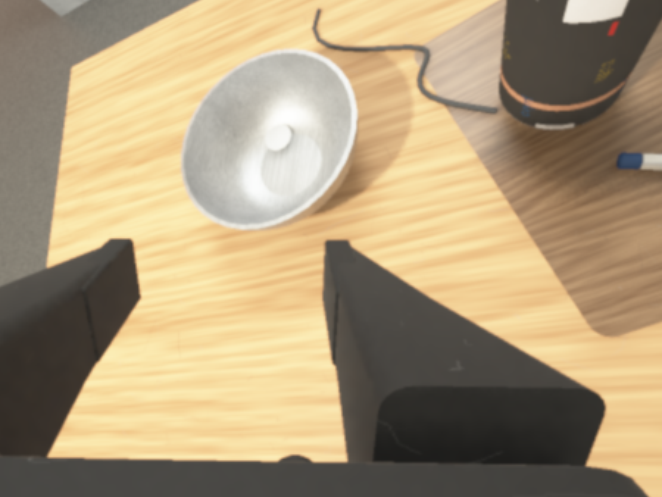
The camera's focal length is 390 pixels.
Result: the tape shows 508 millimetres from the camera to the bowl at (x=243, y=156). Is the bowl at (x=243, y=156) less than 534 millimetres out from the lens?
Yes.
